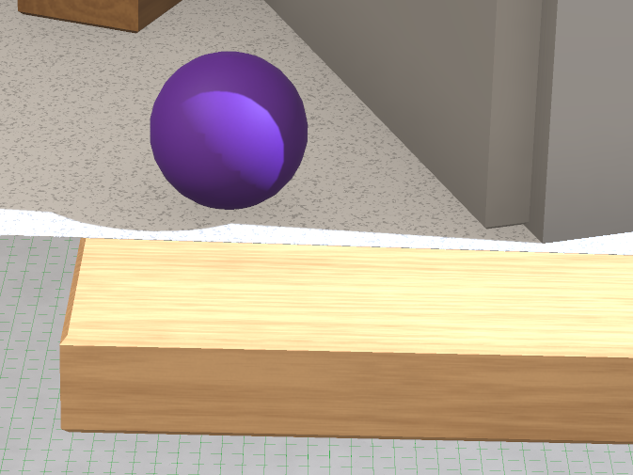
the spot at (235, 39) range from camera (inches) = 36.8
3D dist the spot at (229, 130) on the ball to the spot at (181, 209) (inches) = 1.5
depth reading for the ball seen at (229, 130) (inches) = 30.5
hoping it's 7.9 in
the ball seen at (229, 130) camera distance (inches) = 30.5
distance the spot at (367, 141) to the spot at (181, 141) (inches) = 3.7
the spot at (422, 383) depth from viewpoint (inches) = 28.8
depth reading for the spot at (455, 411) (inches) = 28.9
